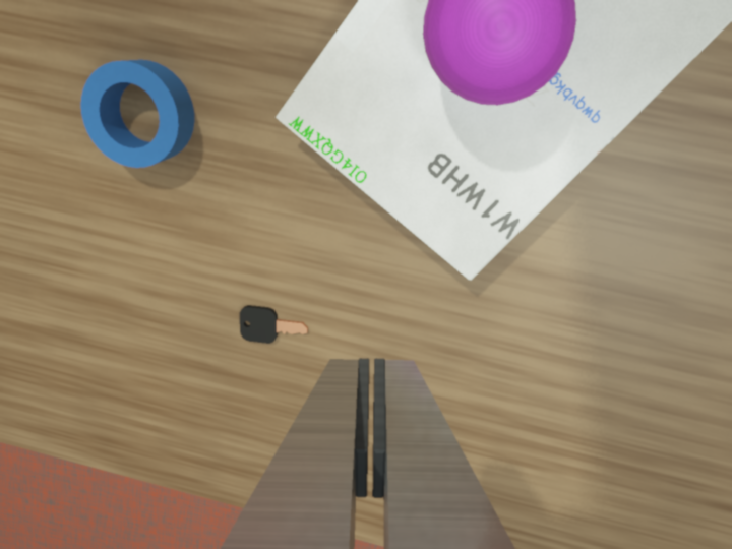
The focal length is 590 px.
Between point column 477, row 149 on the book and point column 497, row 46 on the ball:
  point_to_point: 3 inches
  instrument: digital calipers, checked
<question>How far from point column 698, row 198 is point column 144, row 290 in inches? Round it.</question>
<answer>13</answer>
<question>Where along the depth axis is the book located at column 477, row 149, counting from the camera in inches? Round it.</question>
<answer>11</answer>
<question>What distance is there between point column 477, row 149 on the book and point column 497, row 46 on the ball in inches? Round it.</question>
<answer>3</answer>
